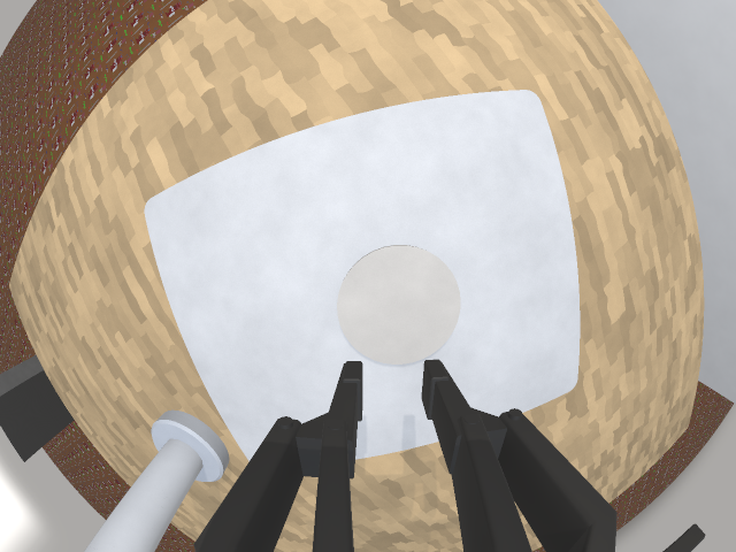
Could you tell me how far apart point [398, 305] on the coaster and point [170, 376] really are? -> It comes to 22.2 cm.
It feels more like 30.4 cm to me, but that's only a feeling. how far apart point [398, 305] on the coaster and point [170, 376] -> The distance is about 22.2 cm.
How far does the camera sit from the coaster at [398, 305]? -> Somewhere near 19.8 cm.
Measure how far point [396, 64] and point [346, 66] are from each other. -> Roughly 3.6 cm in a straight line.
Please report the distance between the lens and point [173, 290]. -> 20 cm, roughly.
